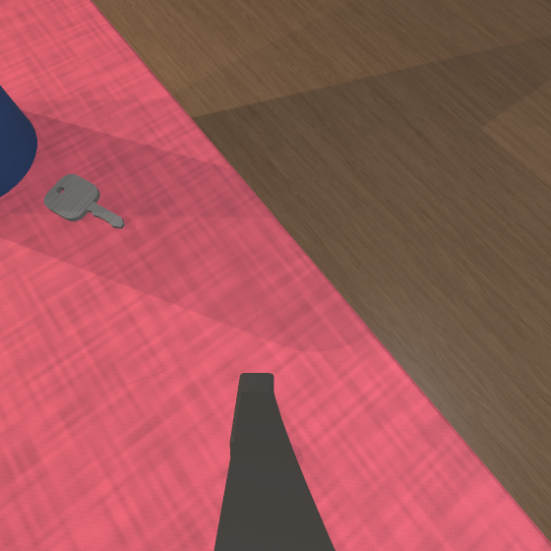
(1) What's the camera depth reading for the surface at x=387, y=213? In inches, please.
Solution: 42.3 inches.
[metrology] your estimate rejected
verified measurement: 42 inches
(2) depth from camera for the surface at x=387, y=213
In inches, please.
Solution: 42 inches.
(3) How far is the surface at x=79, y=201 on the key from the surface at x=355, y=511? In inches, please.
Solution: 8 inches.
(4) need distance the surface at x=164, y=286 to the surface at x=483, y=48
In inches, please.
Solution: 64.7 inches.
